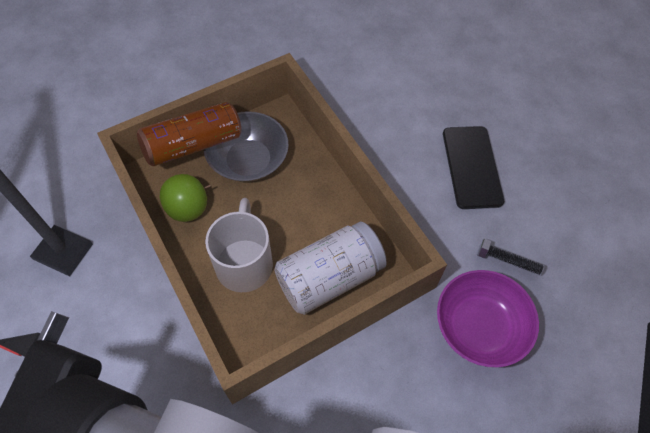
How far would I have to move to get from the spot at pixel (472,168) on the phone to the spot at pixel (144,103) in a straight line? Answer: Looks like 20.3 in.
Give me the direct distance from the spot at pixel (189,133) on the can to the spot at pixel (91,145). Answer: roughly 7.7 in
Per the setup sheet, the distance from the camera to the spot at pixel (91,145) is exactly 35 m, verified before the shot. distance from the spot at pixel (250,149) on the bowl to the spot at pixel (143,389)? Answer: Around 14.4 in.
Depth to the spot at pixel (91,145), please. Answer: Roughly 34.7 in. The 35 m figure must have the wrong number or unit.
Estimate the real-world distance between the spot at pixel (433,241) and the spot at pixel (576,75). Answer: The distance is about 15.9 in.
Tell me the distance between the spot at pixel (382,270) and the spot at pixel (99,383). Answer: Just about 17.7 in.
